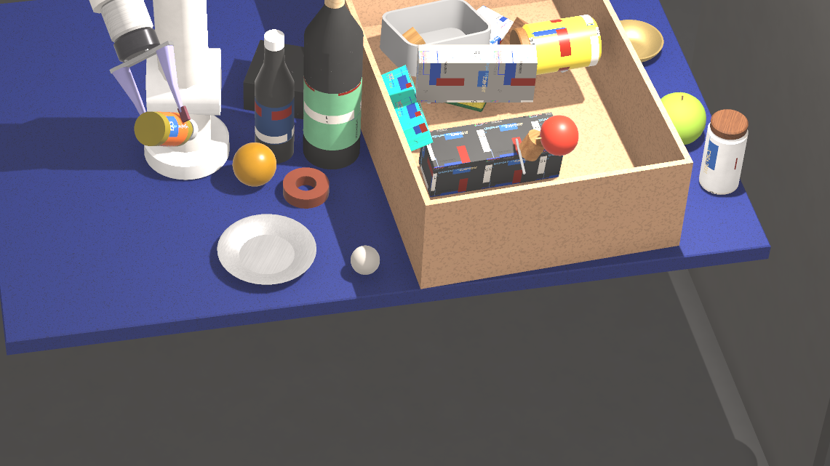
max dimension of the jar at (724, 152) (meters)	0.14
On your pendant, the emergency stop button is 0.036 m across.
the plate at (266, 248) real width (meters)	0.14
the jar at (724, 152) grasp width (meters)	0.06
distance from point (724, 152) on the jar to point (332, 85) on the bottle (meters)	0.59
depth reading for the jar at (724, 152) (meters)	3.44
